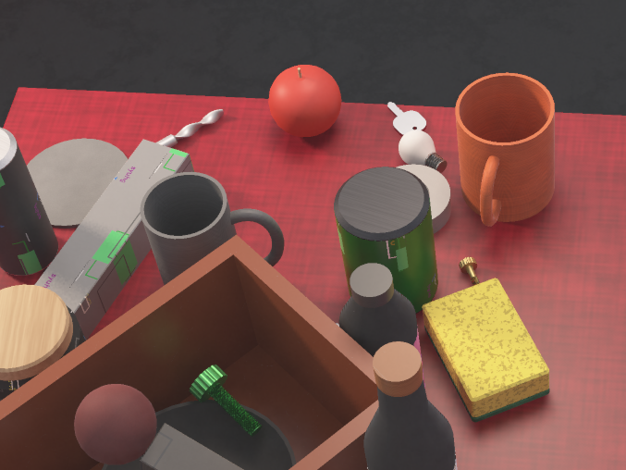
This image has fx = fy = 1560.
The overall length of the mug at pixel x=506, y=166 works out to 12 cm.
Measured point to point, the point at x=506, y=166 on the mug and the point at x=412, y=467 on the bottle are 34 cm apart.
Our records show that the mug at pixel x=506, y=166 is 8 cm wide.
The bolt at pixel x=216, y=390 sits 122 cm from the camera.
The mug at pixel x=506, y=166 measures 8 cm across.
